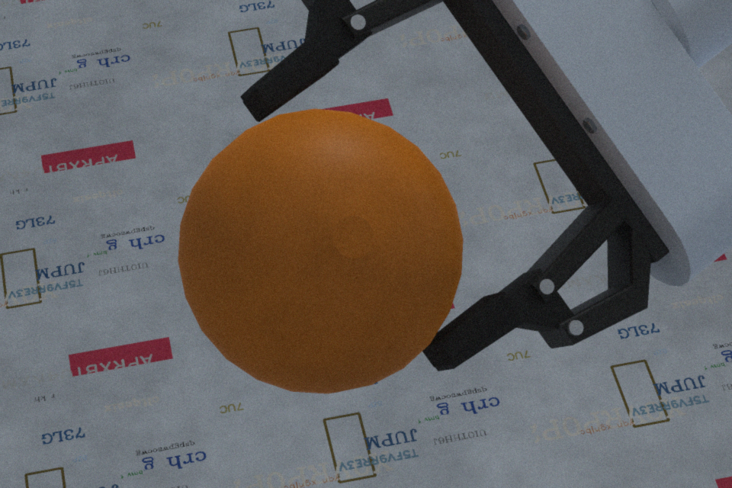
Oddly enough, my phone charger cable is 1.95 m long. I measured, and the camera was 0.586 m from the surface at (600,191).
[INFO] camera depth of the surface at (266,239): 0.526 m
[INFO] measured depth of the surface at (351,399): 1.64 m
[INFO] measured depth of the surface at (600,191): 0.586 m
